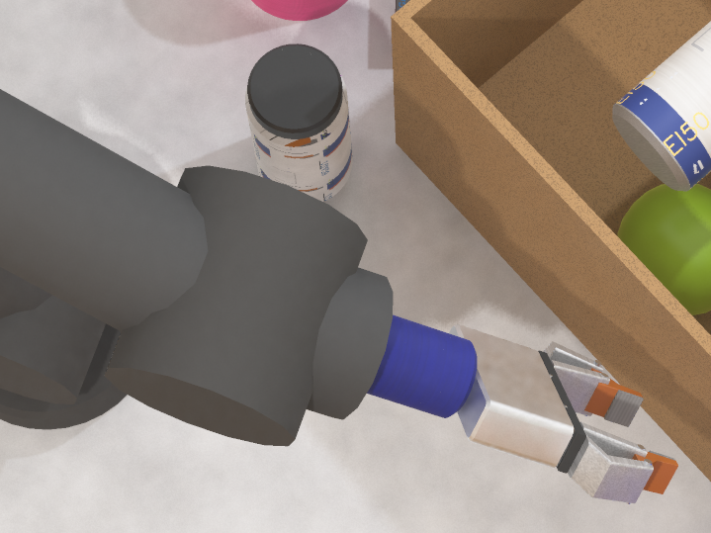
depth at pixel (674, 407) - 1.64 meters
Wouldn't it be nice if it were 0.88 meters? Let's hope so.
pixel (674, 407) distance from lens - 1.64 meters
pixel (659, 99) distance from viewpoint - 1.56 meters
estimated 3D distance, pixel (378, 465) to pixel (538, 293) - 0.15 meters
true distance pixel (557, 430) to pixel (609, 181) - 0.36 meters
